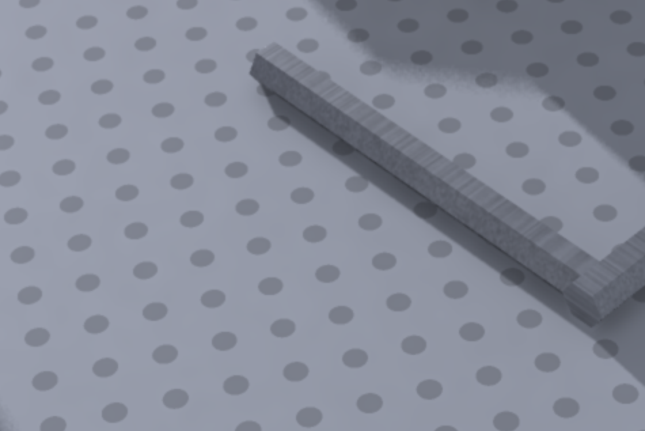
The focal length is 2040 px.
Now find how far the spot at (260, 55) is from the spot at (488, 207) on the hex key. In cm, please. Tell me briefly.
I'd say 5.6cm.
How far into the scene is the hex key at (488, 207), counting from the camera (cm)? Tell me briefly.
Somewhere near 32.8cm.
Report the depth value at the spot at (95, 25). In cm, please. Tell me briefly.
Roughly 38cm from the viewpoint.
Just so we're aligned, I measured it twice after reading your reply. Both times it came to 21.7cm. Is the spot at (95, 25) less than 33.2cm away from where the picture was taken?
yes
